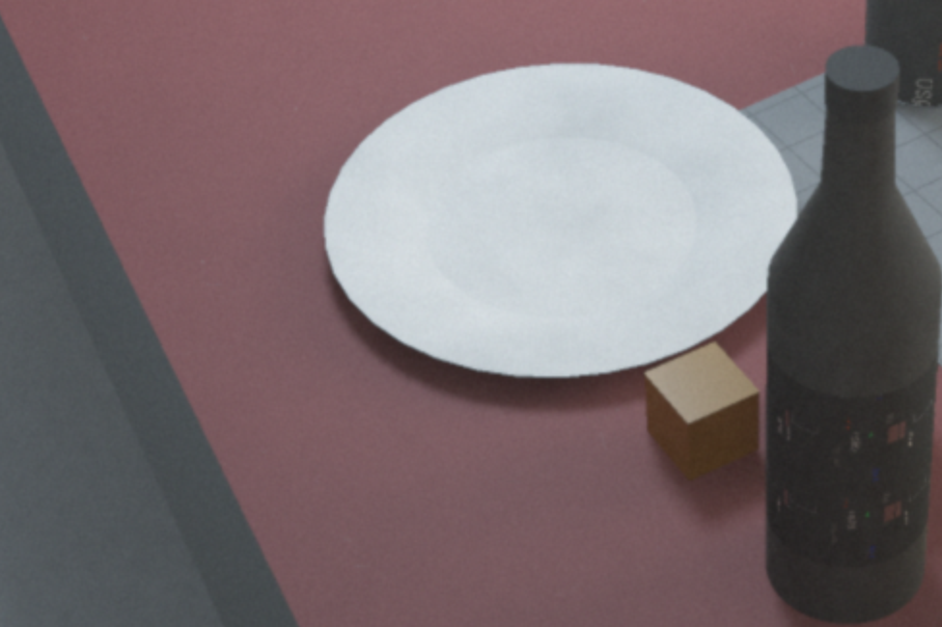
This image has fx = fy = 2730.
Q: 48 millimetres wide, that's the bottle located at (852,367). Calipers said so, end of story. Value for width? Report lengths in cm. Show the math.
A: Real span = 4.8 cm, as given
Answer: 4.8 cm
